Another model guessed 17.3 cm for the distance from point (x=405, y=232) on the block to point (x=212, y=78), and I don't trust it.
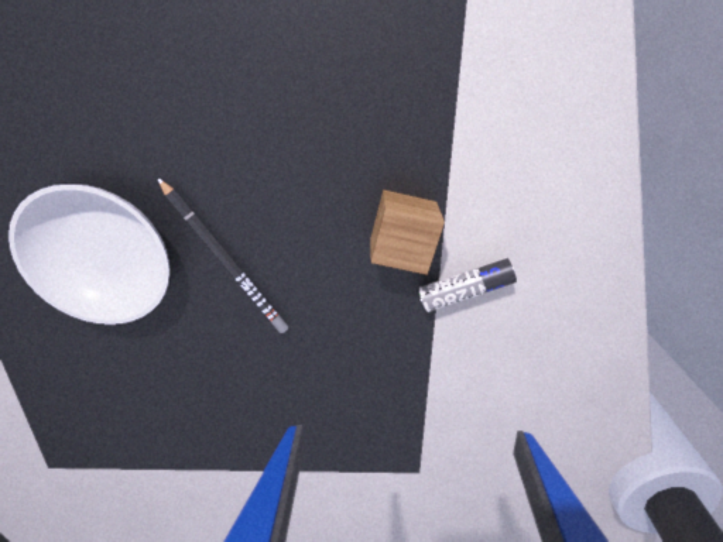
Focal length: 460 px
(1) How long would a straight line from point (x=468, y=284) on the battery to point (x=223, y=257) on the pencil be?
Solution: 16.8 cm.
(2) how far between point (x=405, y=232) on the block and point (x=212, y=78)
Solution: 14.5 cm.
